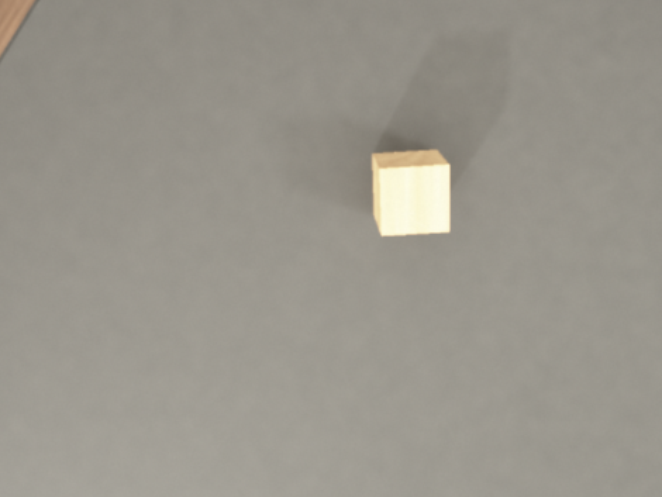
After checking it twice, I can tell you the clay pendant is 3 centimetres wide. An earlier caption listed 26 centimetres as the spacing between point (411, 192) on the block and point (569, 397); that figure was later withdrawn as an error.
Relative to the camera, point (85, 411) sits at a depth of 37 centimetres.
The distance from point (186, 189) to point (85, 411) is 12 centimetres.
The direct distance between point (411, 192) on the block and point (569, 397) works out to 14 centimetres.
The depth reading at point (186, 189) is 33 centimetres.
